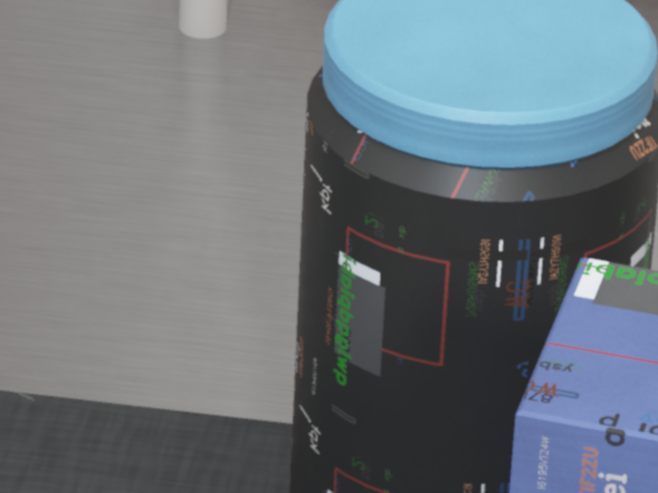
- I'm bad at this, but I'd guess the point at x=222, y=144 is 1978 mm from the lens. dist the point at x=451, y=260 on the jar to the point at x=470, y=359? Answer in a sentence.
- That's roughly 27 mm.
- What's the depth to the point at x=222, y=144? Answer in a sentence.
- The depth is 2413 mm.
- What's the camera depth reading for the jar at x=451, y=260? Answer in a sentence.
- It's 956 mm away.
